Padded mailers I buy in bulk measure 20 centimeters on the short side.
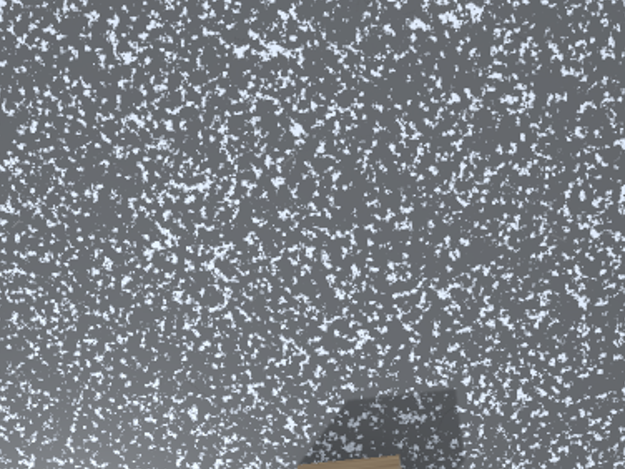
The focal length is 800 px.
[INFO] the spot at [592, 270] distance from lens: 21 centimeters
